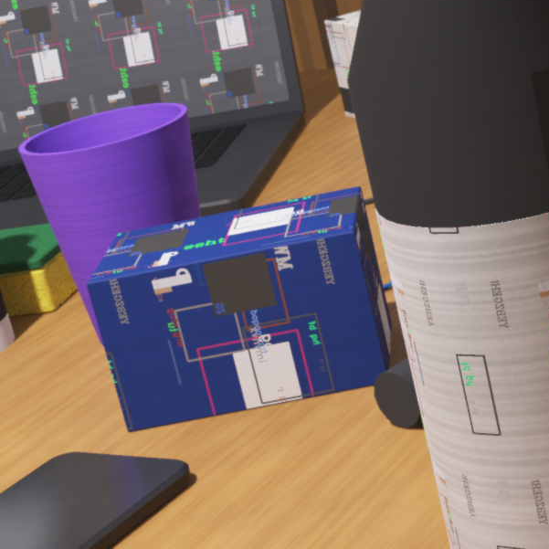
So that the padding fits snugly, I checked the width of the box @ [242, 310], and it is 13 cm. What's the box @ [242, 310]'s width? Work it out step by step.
True span ≈ 13.0 cm (as stated)
So the width is 13.0 cm.
